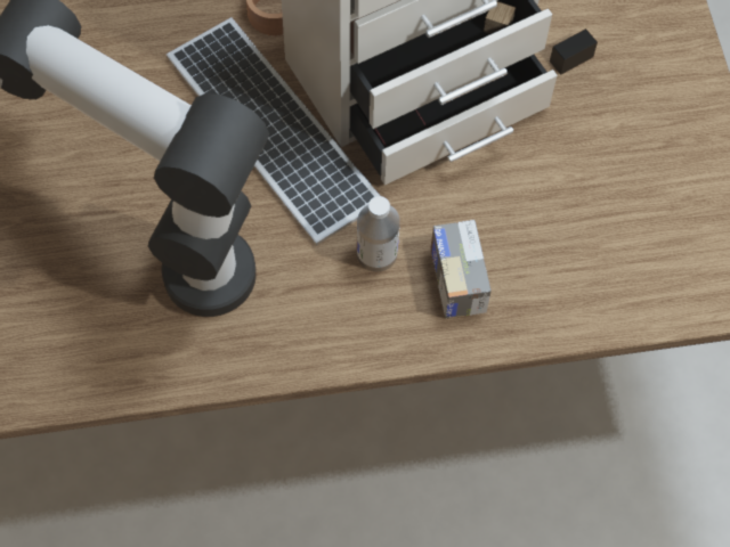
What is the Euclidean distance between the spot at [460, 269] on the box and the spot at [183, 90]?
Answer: About 0.58 metres
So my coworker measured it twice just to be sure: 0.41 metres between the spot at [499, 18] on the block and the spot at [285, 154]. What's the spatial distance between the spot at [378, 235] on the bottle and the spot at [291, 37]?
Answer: About 0.4 metres
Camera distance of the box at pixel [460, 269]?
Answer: About 2.07 metres
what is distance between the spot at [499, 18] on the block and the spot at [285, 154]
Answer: 0.41 metres
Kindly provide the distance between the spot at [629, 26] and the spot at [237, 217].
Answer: About 0.84 metres
